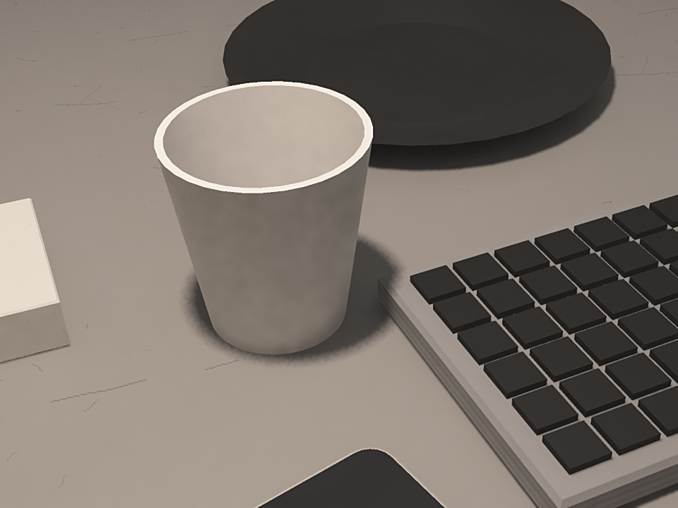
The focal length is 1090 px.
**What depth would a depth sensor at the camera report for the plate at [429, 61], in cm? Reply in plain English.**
Measured from the camera, the plate at [429, 61] is 60.1 cm away.

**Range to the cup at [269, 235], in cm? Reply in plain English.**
The camera sees the cup at [269, 235] at a depth of 37.2 cm.

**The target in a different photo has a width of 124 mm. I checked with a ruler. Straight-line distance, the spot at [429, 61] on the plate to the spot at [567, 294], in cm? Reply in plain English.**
Measured point to point, the spot at [429, 61] on the plate and the spot at [567, 294] are 22.4 cm apart.

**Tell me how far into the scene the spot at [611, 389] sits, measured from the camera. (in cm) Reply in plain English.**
The depth of the spot at [611, 389] is 37.2 cm.

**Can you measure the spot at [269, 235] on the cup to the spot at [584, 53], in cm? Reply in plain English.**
Going straight from the spot at [269, 235] on the cup to the spot at [584, 53] covers 27.8 cm.

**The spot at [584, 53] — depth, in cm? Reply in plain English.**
The spot at [584, 53] is at a depth of 58 cm.

